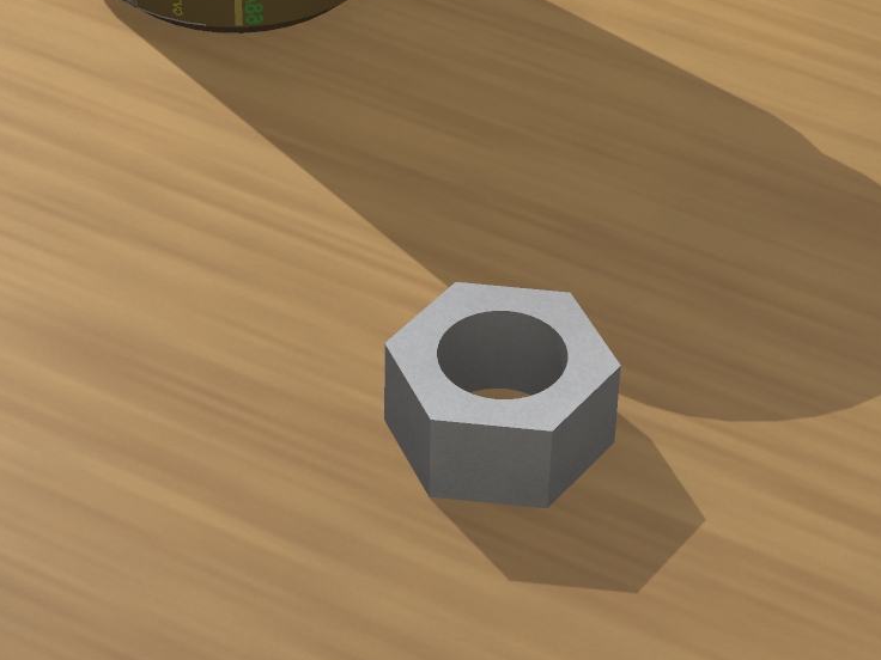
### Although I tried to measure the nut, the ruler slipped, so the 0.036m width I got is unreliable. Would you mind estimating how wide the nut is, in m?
0.044m

